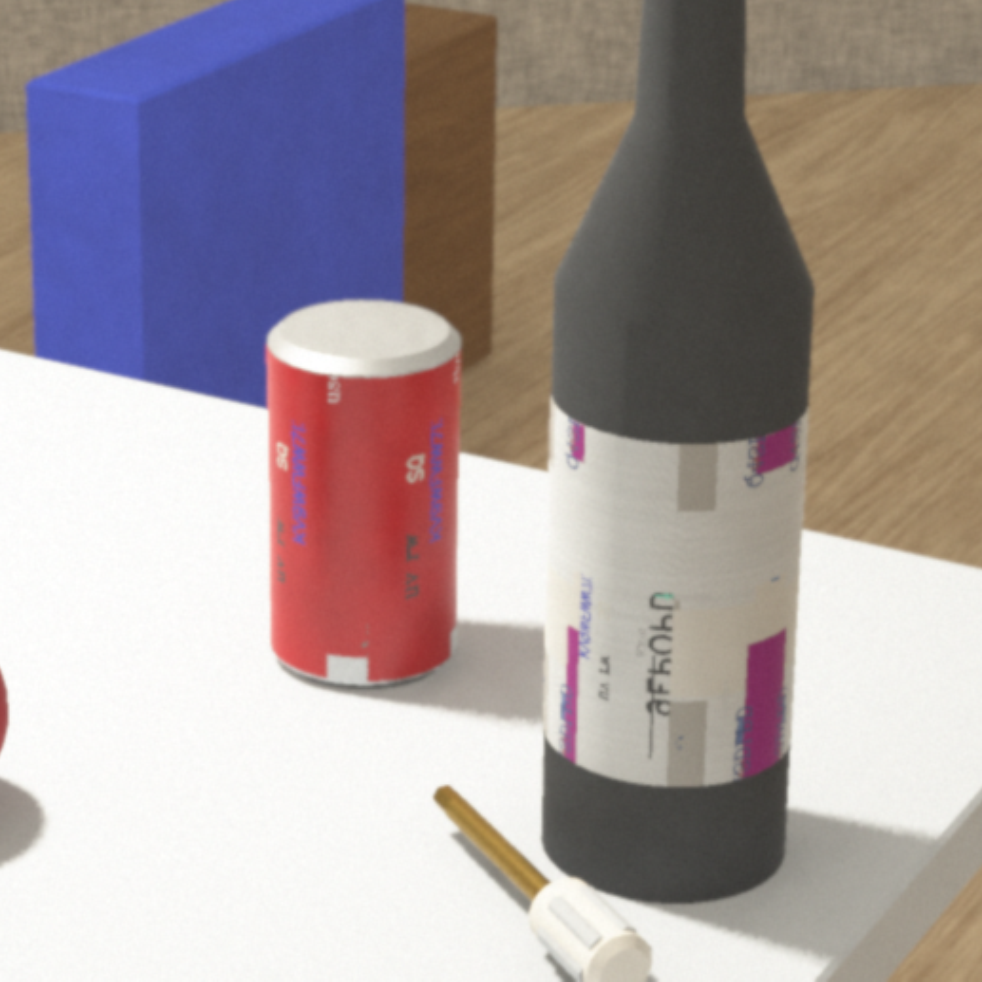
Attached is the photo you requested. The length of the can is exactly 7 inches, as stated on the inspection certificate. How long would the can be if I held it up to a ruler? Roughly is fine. 7 inches
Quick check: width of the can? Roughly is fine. about 3 inches
